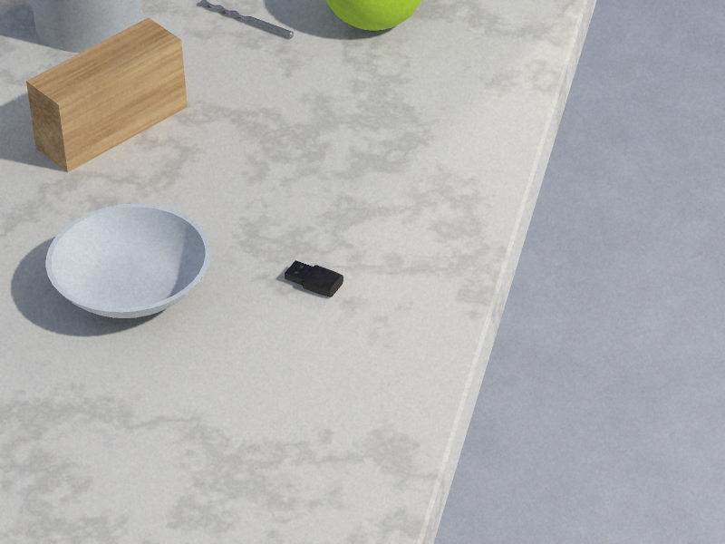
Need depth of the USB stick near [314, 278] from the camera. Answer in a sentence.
The distance from the camera to the USB stick near [314, 278] is 136 centimetres.
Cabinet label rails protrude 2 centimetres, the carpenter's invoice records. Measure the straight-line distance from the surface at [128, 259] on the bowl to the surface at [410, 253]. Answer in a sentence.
The vector from the surface at [128, 259] on the bowl to the surface at [410, 253] has a length of 15 centimetres.
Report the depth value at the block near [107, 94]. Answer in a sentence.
The block near [107, 94] is at a depth of 144 centimetres.
